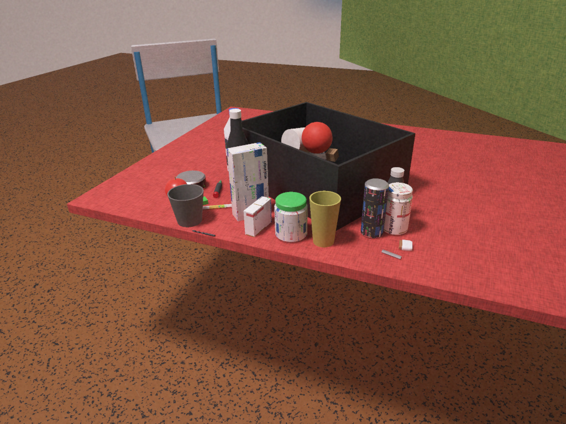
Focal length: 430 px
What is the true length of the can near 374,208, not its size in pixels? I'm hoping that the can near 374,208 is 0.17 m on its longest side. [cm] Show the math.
Depth ≈ 98.1 cm
Endpoints: (371, 238), (377, 179)
Size in the image = √((377 - 371)² + (238 - 179)²) = 59 px
Physical size = depth · size in the image / focal length = 98.1 · 59 / 430 = 13.5 cm
